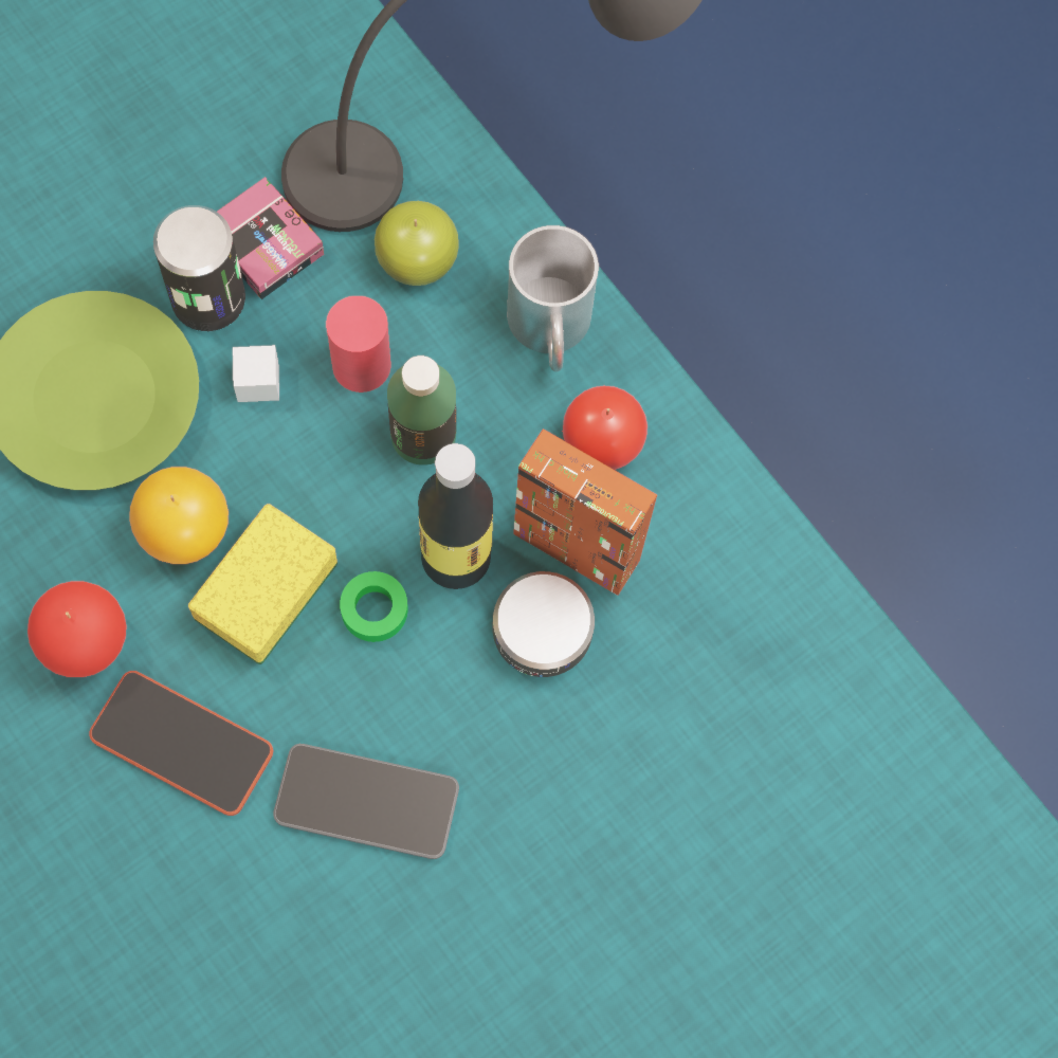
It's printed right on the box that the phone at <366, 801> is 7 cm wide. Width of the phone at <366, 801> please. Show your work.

Physical size ~ 7.0 cm (from the question)
No estimate is needed, so the answer is 7.0 cm.
